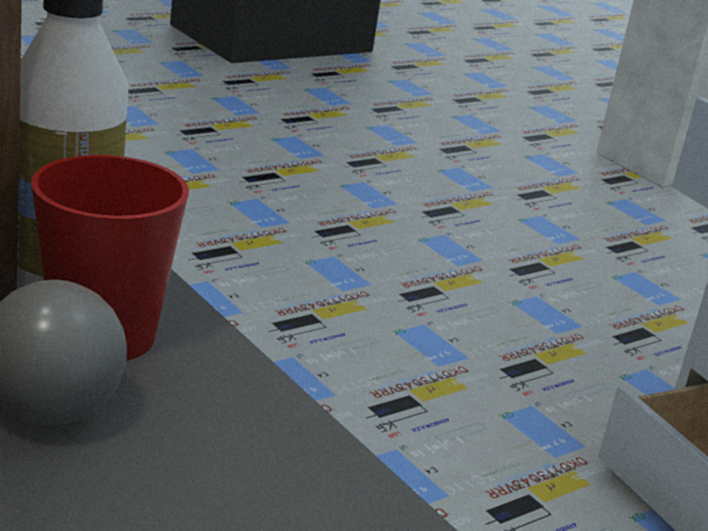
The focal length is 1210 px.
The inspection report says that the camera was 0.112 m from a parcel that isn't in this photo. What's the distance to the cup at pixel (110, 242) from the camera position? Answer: Roughly 0.579 m from the viewpoint.
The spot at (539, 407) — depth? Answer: Approximately 1.919 m.
